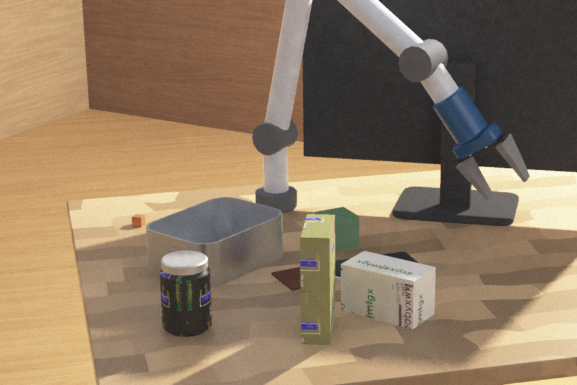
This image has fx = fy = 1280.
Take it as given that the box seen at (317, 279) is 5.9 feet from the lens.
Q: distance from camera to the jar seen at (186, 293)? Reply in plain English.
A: 6 feet from the camera.
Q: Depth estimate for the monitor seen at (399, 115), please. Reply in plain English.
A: It's 7.7 feet away.
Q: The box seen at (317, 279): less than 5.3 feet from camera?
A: No.
